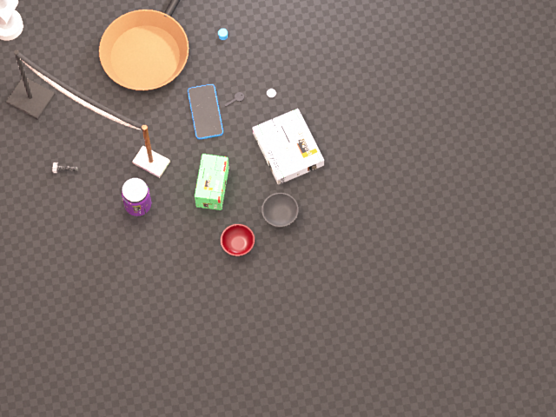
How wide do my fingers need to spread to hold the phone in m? Roughly 0.07 metres
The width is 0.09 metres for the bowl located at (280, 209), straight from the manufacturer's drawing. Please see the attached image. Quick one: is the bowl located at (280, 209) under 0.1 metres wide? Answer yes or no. Yes
